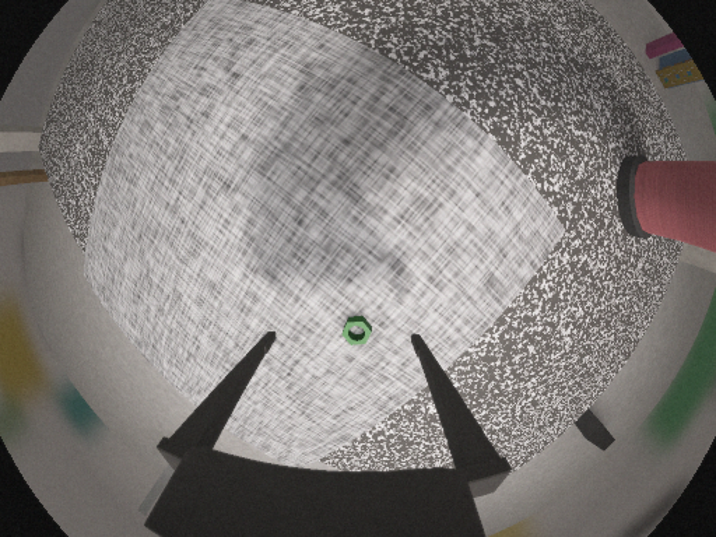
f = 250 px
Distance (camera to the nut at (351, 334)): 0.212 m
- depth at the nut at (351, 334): 0.212 m
